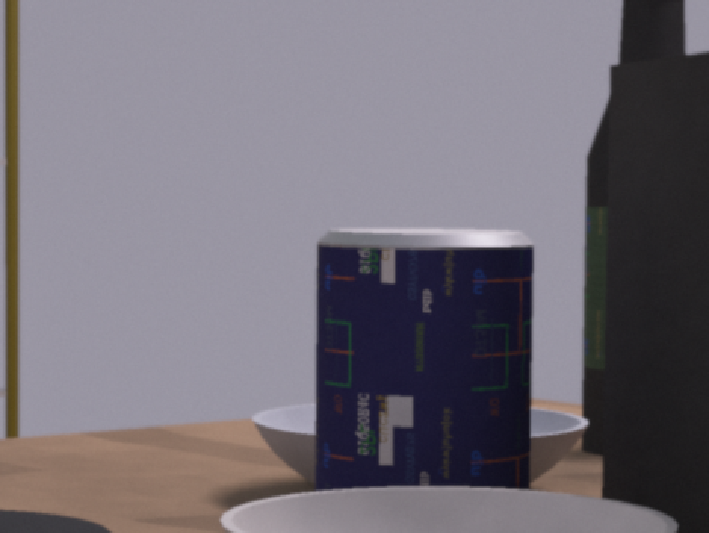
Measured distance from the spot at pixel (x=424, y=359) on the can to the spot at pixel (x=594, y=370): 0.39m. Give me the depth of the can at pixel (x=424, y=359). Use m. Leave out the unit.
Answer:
0.885
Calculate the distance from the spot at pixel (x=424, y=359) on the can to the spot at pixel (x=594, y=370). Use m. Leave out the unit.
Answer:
0.39
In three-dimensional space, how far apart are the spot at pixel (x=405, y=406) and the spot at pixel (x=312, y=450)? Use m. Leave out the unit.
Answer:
0.155
